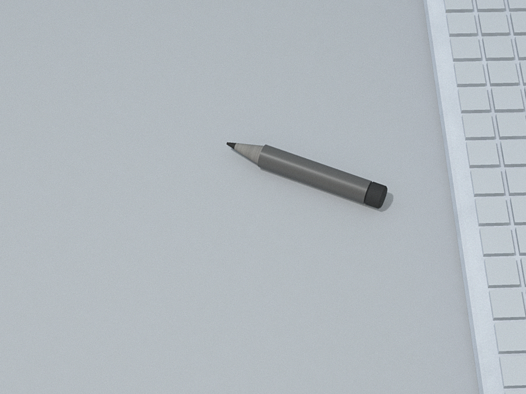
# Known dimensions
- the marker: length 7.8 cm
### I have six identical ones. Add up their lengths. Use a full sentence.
That would be 46.8 cm.

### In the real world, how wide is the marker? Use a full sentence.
The marker measures 1.1 cm across.

